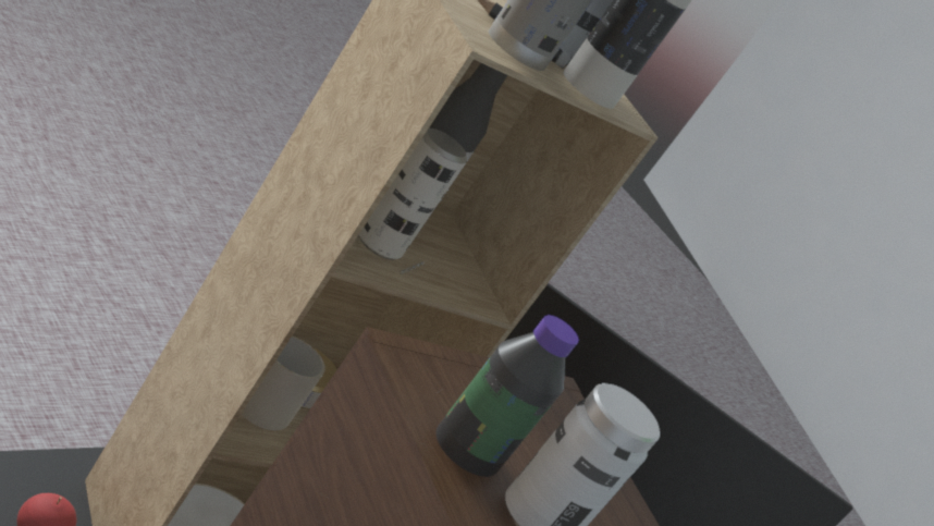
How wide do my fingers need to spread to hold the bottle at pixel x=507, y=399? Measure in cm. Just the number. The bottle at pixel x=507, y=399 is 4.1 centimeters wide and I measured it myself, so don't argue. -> 4.1
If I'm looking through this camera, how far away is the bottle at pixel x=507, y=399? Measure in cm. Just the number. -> 63.9
